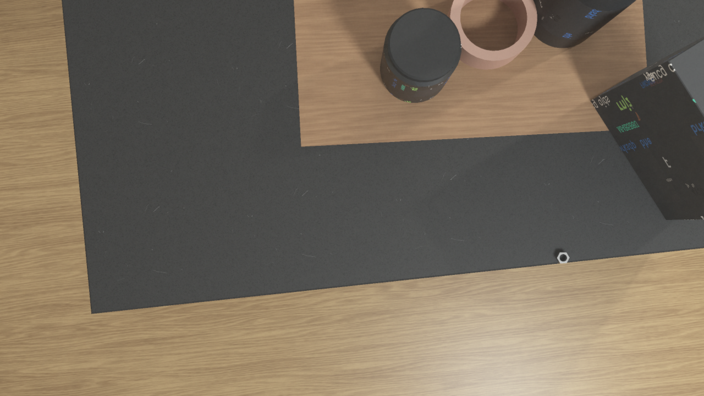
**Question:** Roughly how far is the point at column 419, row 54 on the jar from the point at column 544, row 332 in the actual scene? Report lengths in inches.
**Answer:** 46.4

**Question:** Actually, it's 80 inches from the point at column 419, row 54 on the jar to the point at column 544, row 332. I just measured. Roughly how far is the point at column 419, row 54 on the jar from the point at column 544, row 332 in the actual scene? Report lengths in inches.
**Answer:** 80

